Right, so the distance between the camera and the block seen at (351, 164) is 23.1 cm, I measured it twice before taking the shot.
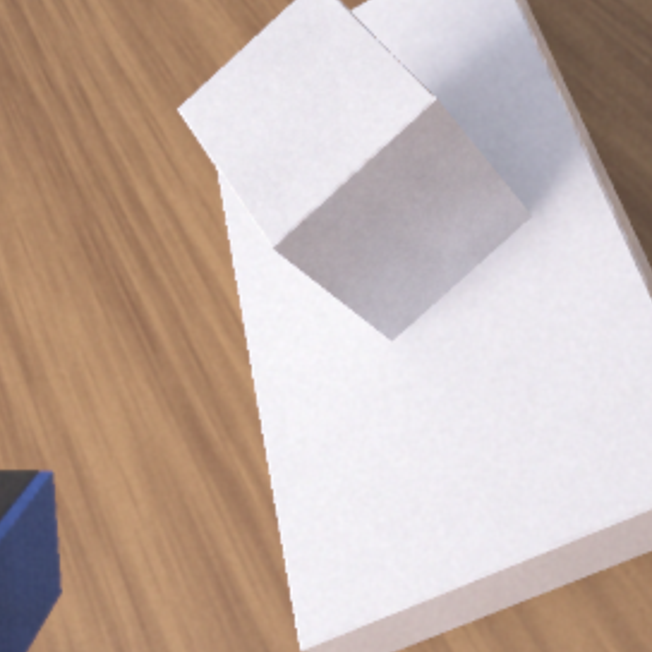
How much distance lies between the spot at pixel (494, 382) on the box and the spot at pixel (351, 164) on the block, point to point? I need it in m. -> 0.067 m.
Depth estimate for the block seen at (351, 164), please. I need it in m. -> 0.231 m.
